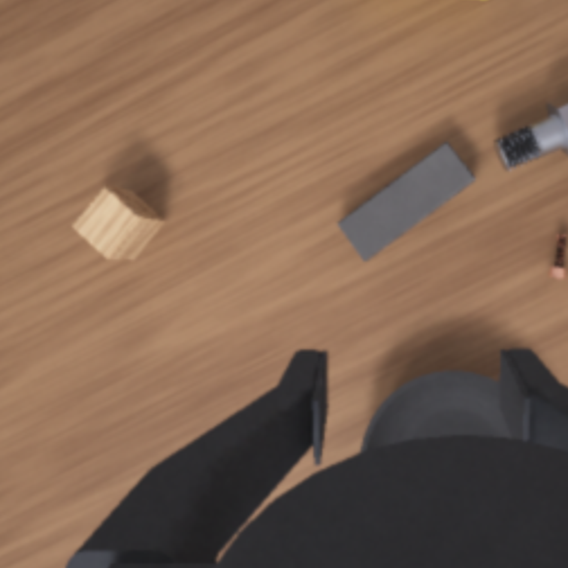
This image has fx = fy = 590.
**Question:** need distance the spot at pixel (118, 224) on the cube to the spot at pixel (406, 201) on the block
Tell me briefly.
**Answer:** They're about 16.3 cm apart.

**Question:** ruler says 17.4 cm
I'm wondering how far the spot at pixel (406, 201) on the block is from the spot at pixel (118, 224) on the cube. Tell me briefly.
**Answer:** According to the information above, 17.4 cm.

